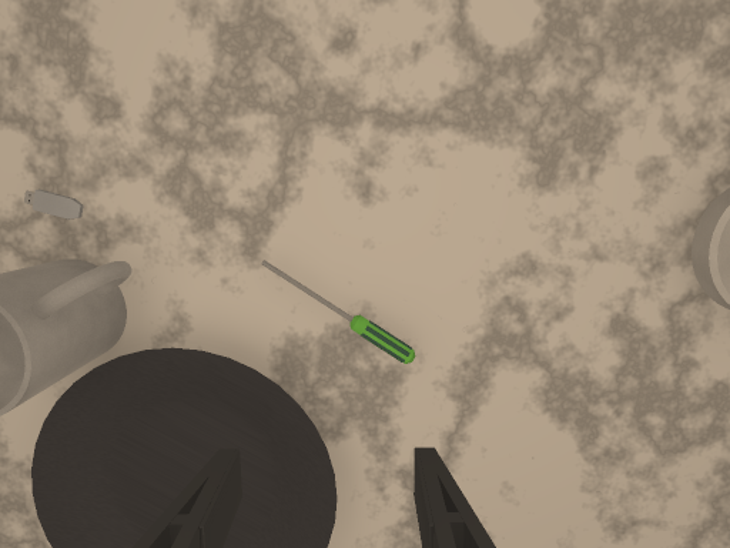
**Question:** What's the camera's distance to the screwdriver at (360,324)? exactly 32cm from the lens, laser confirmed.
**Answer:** 32cm

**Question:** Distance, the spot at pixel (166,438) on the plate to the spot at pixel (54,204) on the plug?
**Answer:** 17.3cm

